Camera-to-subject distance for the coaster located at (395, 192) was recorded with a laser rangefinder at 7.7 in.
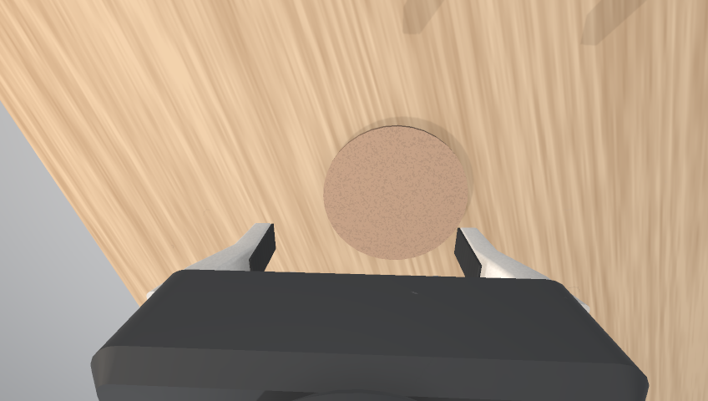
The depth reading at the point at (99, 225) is 8.9 in.
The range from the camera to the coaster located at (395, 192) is 7.7 in.
